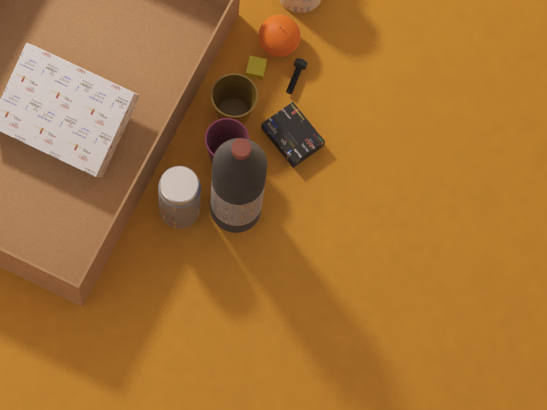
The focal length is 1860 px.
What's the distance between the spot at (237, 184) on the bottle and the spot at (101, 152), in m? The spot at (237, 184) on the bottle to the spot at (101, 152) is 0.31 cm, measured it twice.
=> 0.31 cm can't be right. It looks like about 0.31 metres.
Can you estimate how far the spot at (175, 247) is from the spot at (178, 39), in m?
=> Approximately 0.38 metres.
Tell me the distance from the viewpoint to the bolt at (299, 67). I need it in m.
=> Somewhere near 3.26 metres.
